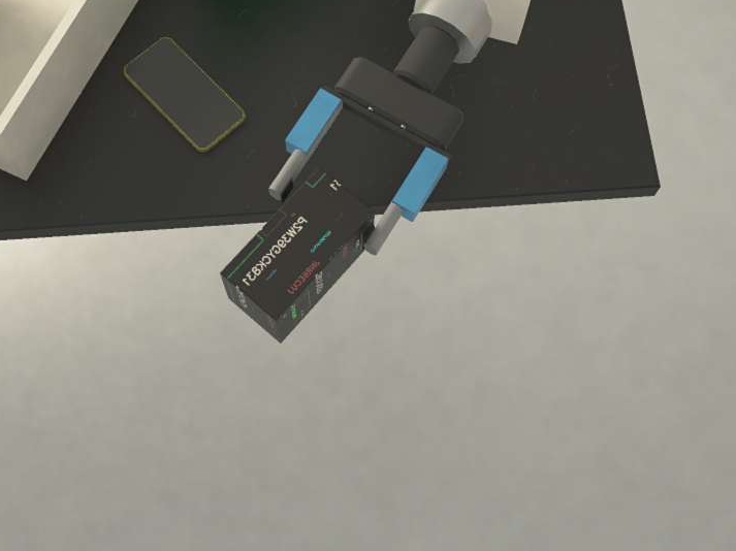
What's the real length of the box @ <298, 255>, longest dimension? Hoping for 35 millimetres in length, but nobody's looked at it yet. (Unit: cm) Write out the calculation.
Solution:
Depth ≈ 101.7 cm
Opposite edges: (246, 313), (352, 194)
Size in pixels = sqrt((352 - 246)^2 + (313 - 194)^2) = 159 px
Focal length ≈ 1190 px
Real size = depth * size in pixels / focal length = 101.7 * 159 / 1190 = 13.6 cm
